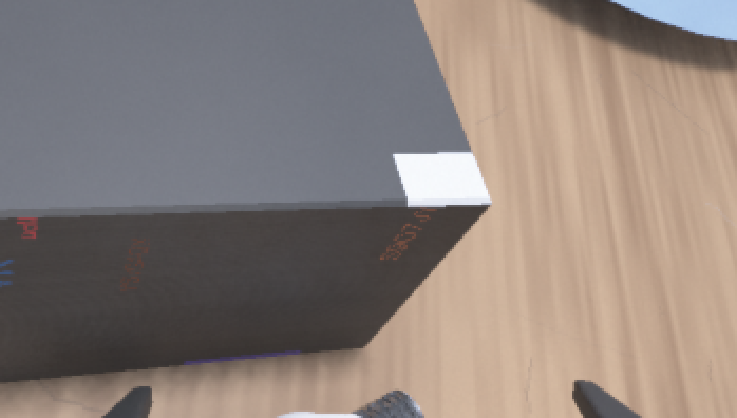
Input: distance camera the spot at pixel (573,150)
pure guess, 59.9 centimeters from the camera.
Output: 24.6 centimeters
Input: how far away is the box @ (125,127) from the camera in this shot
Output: 11.9 centimeters
